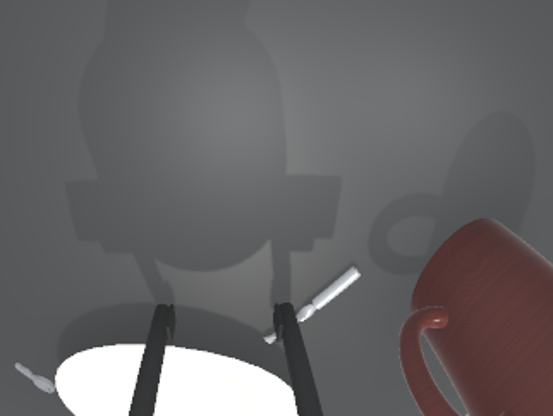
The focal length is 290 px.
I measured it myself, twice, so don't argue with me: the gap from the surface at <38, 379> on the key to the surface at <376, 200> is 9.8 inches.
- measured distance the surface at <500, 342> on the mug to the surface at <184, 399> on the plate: 7.1 inches
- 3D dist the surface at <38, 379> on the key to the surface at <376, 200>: 9.8 inches
